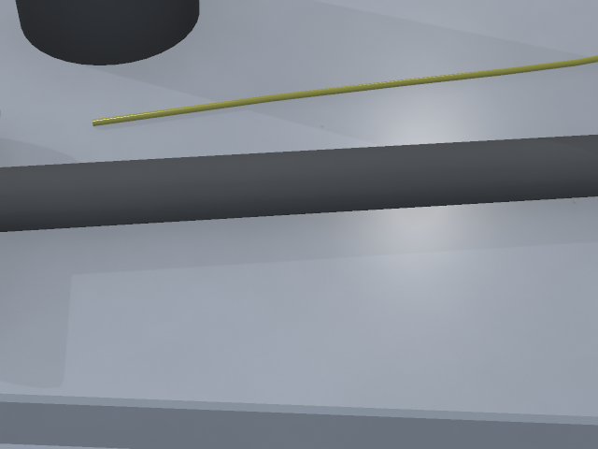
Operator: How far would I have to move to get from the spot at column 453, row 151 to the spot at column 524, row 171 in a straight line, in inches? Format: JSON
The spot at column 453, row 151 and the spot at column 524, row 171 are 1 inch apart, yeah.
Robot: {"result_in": 1}
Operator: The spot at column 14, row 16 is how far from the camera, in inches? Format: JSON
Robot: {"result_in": 18}
